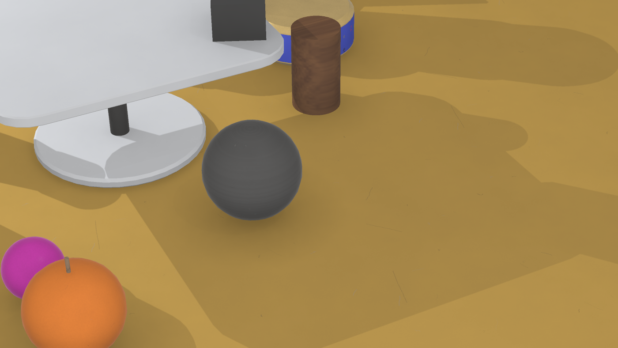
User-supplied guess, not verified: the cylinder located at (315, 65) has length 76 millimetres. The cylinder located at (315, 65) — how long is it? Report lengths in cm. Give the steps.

Depth ≈ 95.3 cm
Endpoints: (315, 15), (315, 115)
Span in pixels = 115 - 15 = 100 px
Focal length ≈ 1270 px
Actual span = depth * span in pixels / focal length = 95.3 * 100 / 1270 = 7.5 cm
